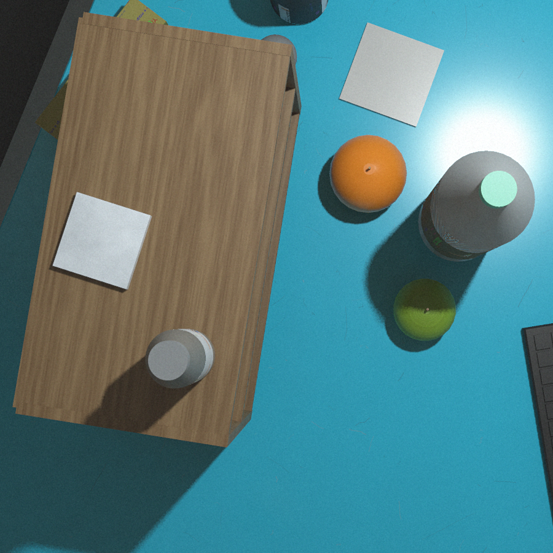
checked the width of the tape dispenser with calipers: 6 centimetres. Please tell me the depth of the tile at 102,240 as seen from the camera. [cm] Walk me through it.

Actual size: about 6.8 cm
Opposite edges: (64, 228), (140, 252)
Size in the image = sqrt((140 - 64)^2 + (252 - 228)^2) = 80 px
Focal length: about 1120 px
Depth = focal length * actual size / size in the image = 1120 * 6.8 / 80 = 95.2 cm
